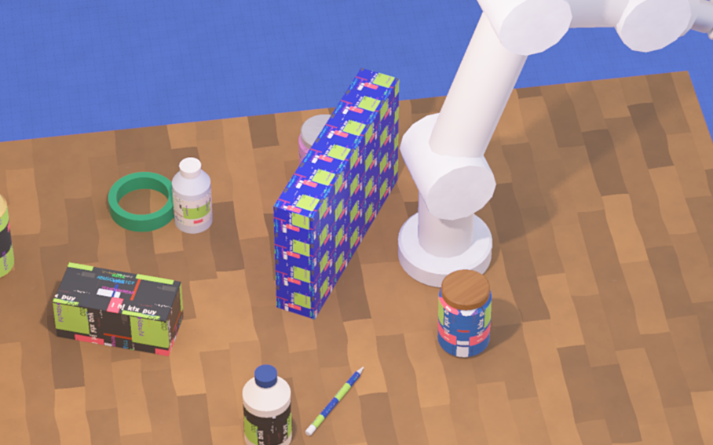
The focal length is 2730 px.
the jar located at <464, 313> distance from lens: 367 centimetres
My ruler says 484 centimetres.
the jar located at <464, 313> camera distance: 484 centimetres
